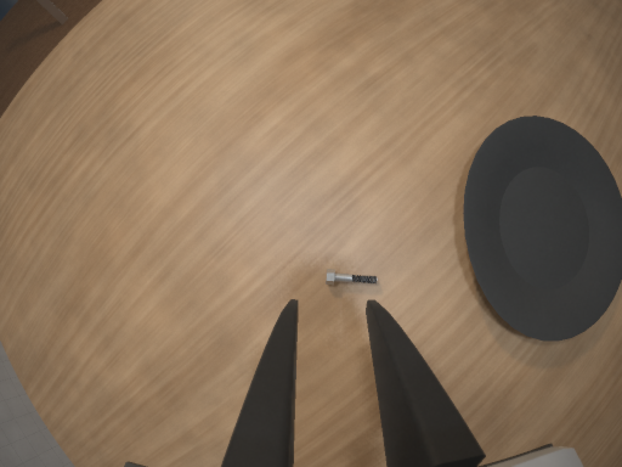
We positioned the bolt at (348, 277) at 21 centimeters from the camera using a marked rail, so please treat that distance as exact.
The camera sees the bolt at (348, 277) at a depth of 21 centimeters.
